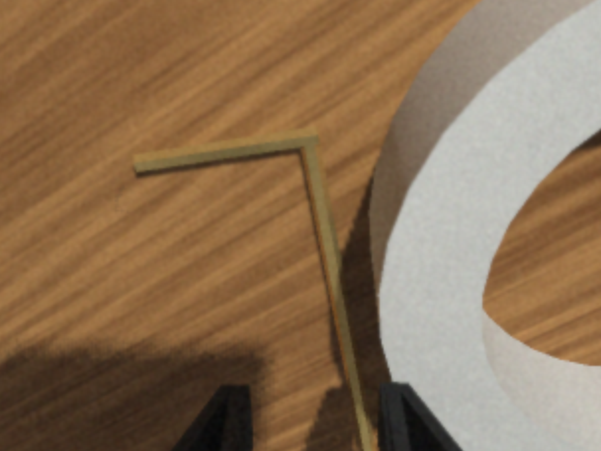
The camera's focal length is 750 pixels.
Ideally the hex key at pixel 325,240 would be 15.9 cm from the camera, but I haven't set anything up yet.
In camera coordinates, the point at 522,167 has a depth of 10.1 cm.
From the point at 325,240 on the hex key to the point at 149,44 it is 4.5 cm.
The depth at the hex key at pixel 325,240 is 13.3 cm.
